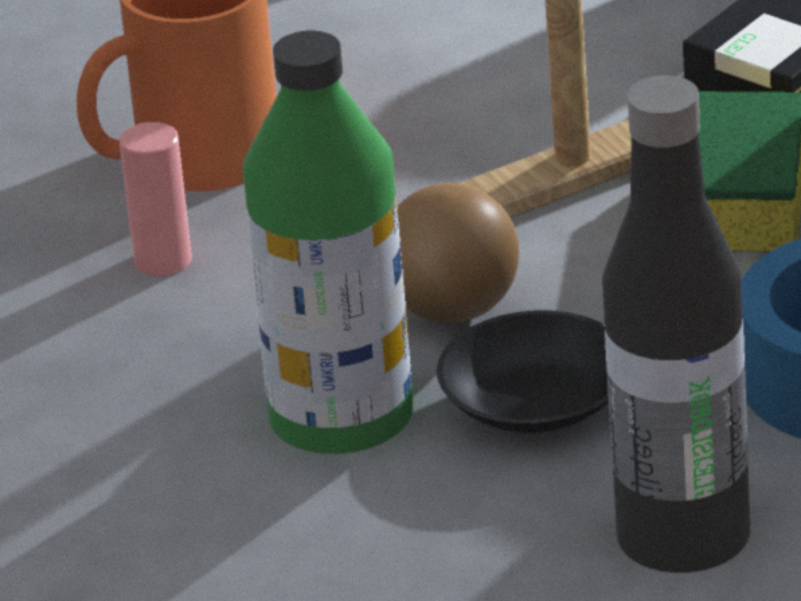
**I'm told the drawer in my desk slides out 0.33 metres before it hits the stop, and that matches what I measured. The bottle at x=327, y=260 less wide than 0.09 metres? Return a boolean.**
true

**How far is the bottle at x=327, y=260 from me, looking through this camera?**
Maybe 2.09 metres.

